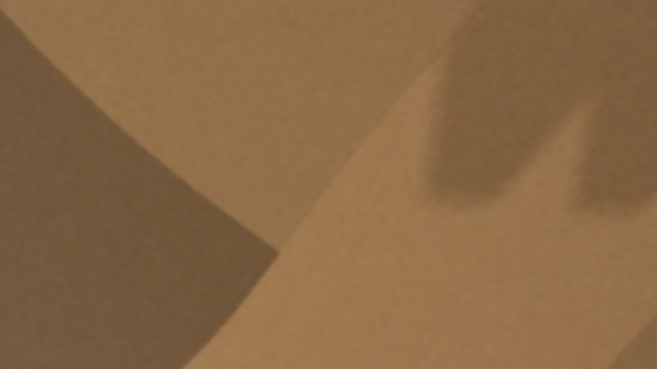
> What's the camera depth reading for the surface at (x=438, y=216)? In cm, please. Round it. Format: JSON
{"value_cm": 11}
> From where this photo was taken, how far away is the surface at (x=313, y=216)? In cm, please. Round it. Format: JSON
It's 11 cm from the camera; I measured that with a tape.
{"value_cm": 11}
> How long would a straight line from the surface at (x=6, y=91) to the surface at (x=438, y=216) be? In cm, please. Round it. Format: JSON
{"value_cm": 6}
